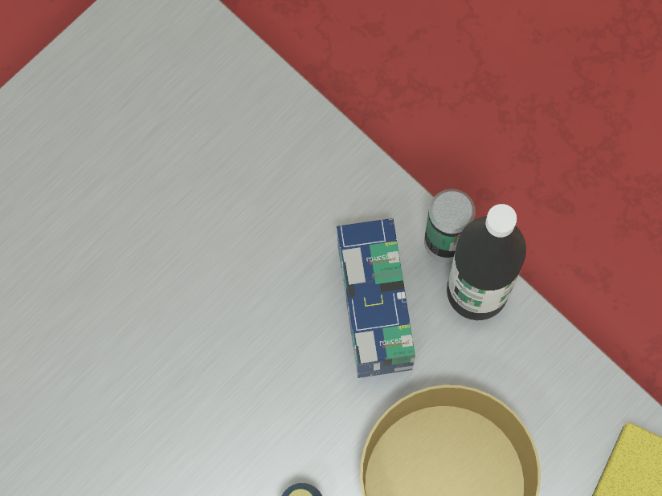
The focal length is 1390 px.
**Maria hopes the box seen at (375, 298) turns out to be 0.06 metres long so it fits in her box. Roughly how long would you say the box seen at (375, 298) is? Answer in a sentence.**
The true length of the box seen at (375, 298), not its pixel size, is 0.18 metres.

